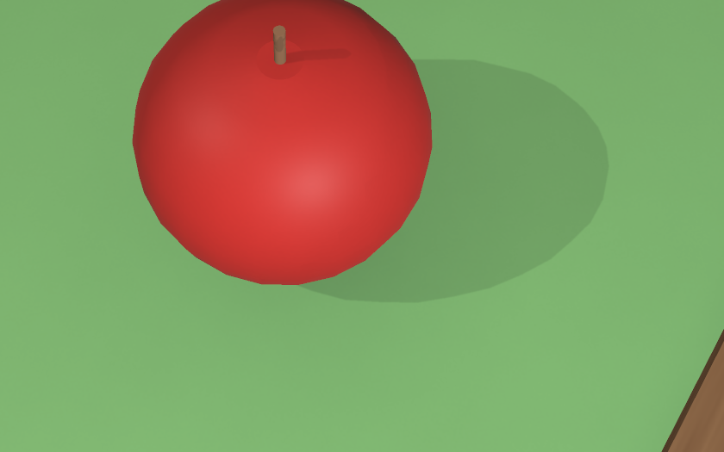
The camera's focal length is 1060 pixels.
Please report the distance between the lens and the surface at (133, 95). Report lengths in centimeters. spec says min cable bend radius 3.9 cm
28.8 cm.
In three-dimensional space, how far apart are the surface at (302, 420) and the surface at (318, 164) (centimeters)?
6.9 cm.
